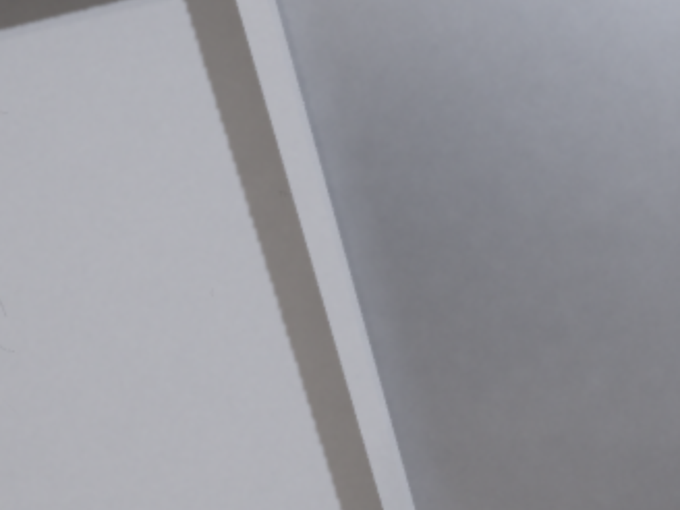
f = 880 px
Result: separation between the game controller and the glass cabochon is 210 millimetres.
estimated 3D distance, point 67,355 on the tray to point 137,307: 15 millimetres
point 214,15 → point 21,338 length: 63 millimetres
